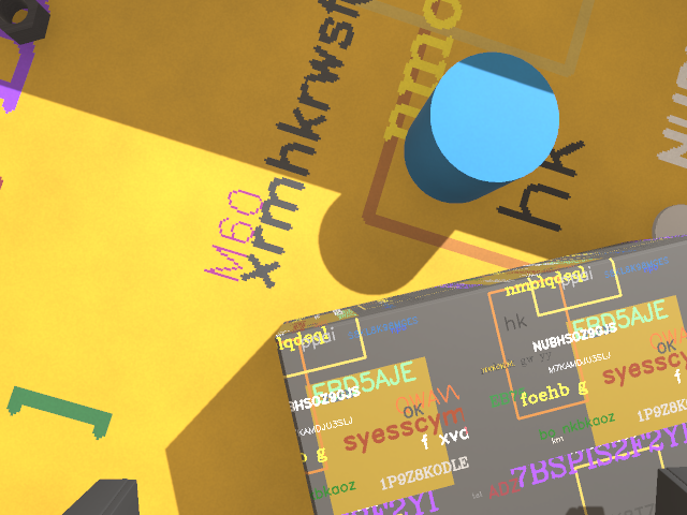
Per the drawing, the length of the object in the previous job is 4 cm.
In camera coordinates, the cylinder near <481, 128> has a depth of 12 cm.
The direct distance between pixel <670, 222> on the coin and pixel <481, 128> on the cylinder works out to 8 cm.
